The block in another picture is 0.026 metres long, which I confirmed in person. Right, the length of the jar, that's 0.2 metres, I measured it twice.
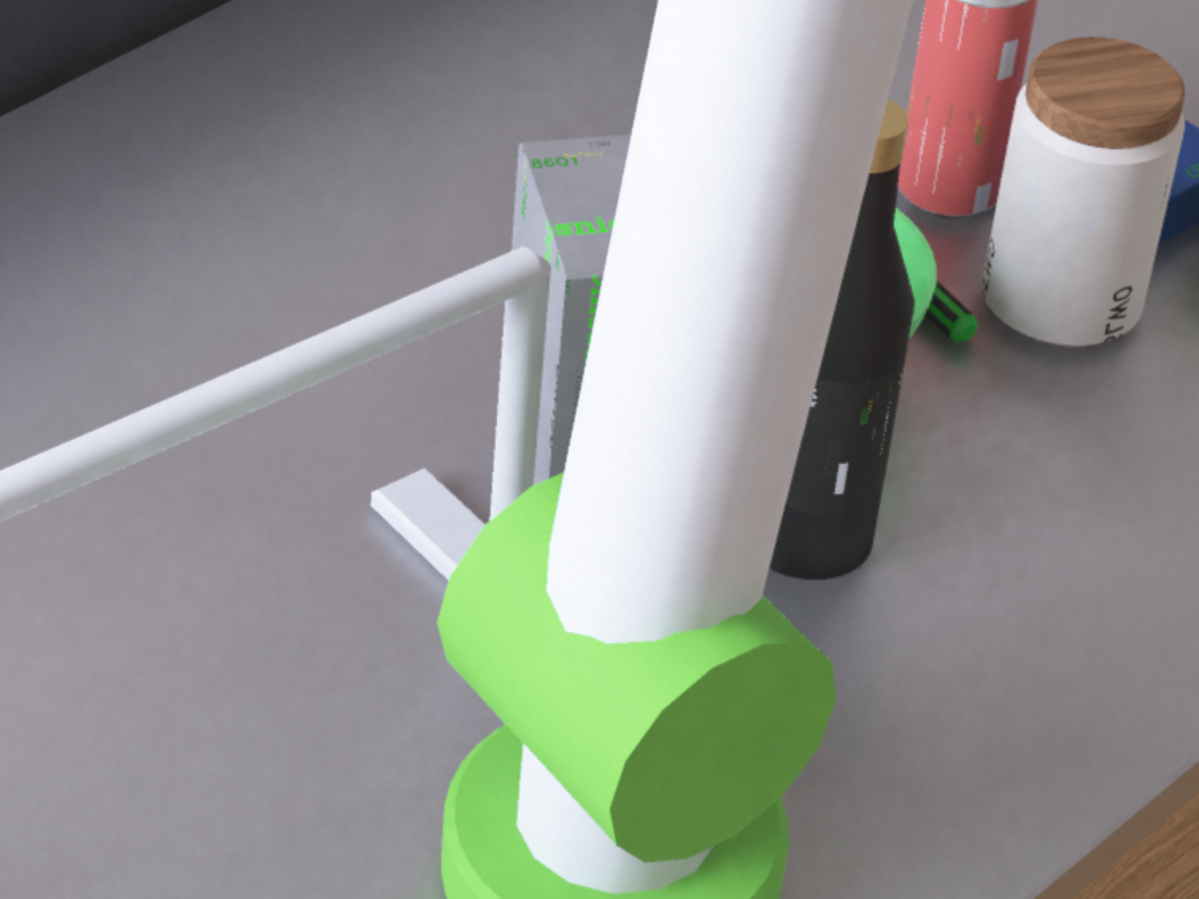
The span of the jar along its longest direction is 0.2 metres.
